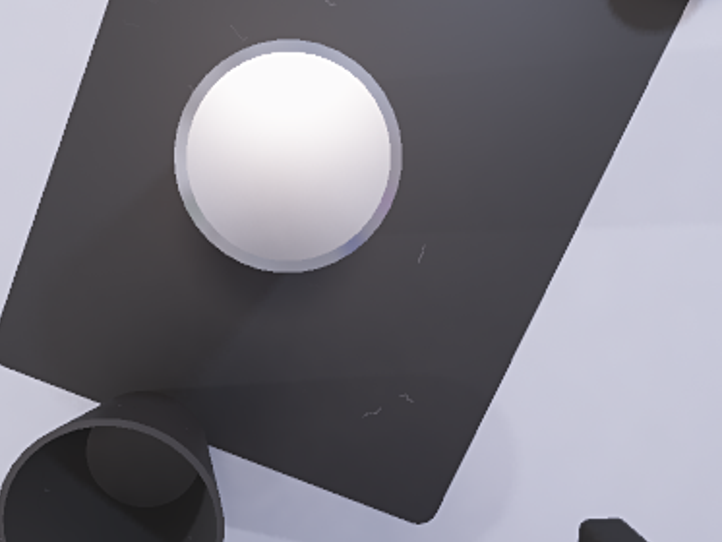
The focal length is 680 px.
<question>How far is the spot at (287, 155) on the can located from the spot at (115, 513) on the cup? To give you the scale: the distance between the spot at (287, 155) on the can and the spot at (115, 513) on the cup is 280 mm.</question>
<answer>280 mm.</answer>
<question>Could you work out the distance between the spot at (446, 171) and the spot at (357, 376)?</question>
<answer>137 mm.</answer>
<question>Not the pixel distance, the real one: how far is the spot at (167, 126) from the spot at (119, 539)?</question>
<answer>250 mm.</answer>
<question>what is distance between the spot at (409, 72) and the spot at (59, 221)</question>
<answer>227 mm.</answer>
